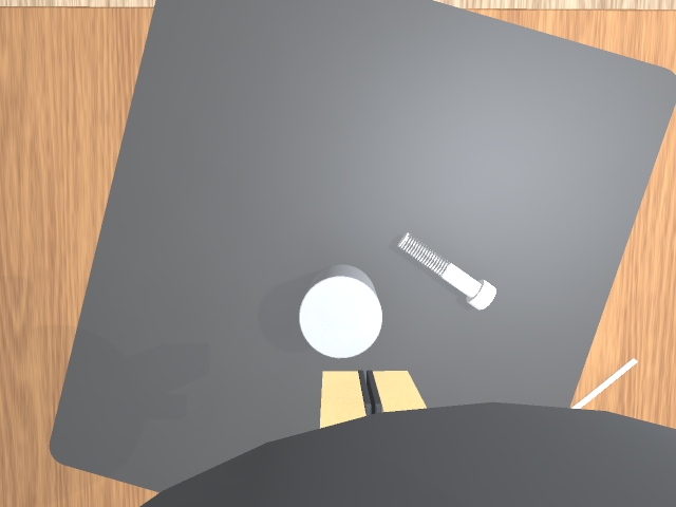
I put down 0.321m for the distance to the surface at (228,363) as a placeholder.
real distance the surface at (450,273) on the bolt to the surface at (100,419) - 0.269m
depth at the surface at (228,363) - 0.319m
